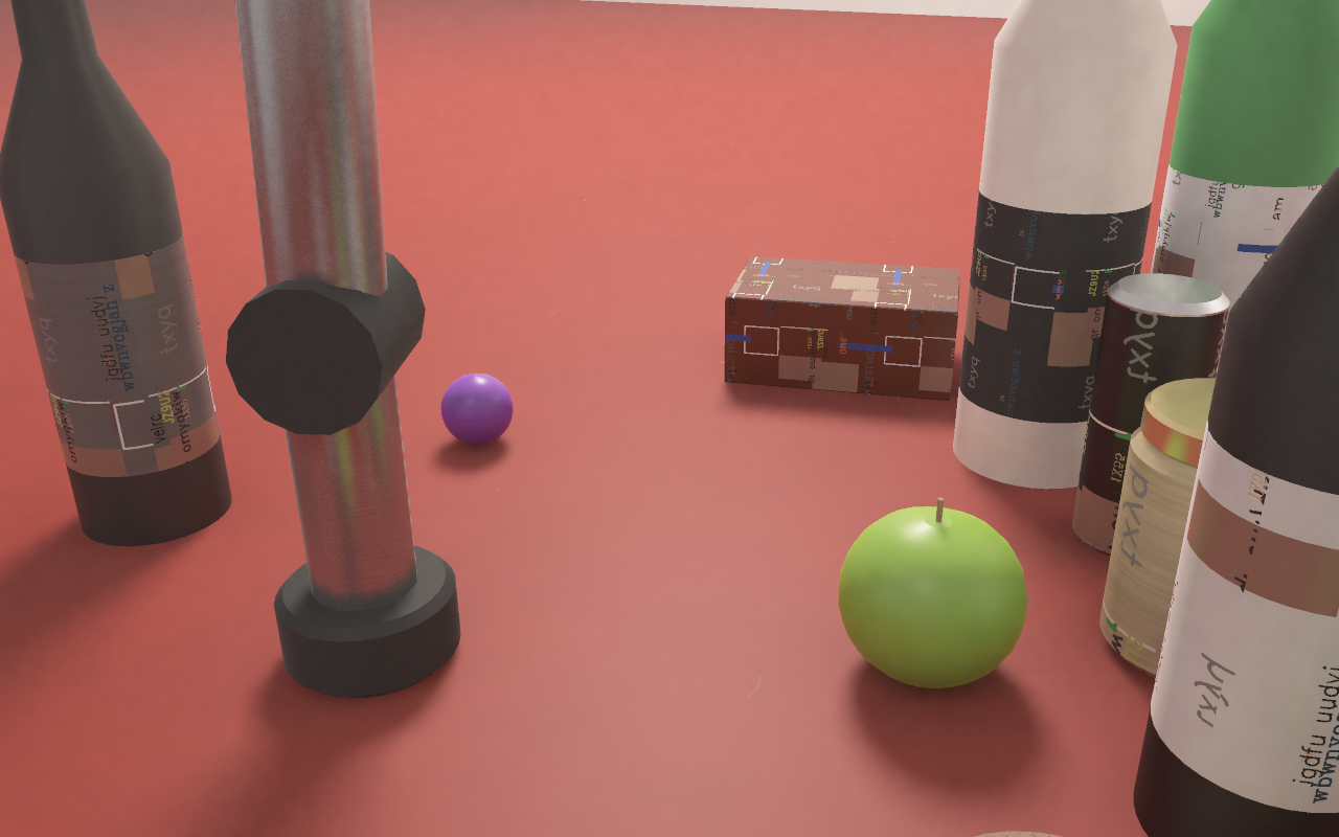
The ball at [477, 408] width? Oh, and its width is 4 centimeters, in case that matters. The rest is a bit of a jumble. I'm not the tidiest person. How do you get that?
Real size ≈ 4.0 cm, as given
There's nothing to calculate: the width is 4.0 cm.
